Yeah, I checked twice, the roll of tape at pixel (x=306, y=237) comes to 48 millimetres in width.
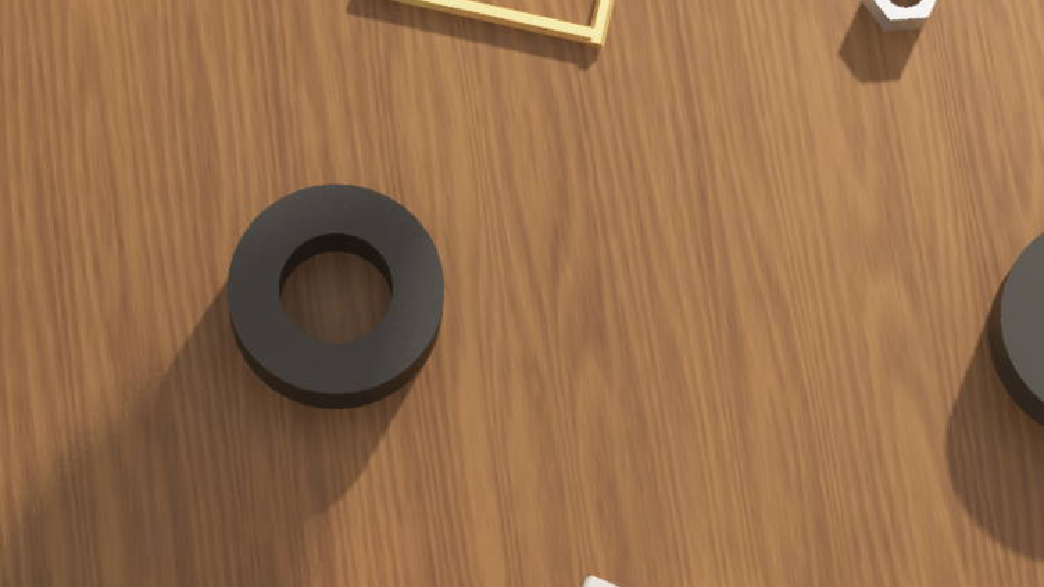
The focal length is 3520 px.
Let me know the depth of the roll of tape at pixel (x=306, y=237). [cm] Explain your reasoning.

Physical span = 4.8 cm (from the question)
Endpoints: (228, 296), (443, 296)
Span in pixels = 443 − 228 = 215 px
Depth = focal length × physical span / span in pixels = 3520 × 4.8 / 215 = 78.6 cm
